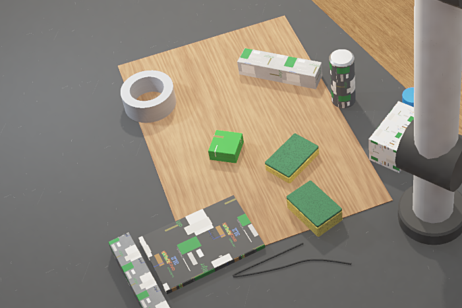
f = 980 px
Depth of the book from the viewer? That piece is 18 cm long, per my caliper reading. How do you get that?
True span ≈ 18.0 cm (from the question)
Opposite edges: (152, 266), (249, 220)
Span in pixels = √((249 - 152)² + (266 - 220)²) = 107 px
Distance from the camera = focal length · true span / span in pixels = 980 · 18.0 / 107 = 164.9 cm
